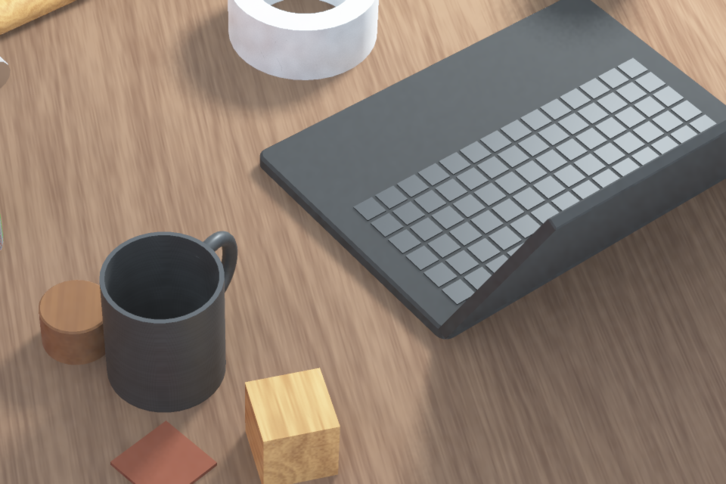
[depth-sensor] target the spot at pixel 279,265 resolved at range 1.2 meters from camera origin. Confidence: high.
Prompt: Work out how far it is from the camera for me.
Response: 1.2 meters

